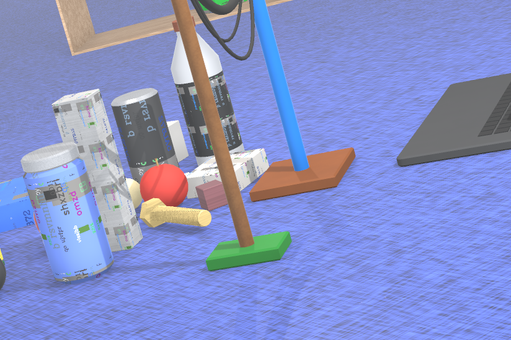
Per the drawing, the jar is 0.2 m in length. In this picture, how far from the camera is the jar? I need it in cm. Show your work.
True size ≈ 20.0 cm, as given
Opposite edges: (46, 146), (87, 280)
Size in the image = √((87 − 46)² + (280 − 146)²) = 140 px
Focal length ≈ 1490 px
Distance from the camera = focal length × true size / size in the image = 1490 × 20.0 / 140 = 212.9 cm
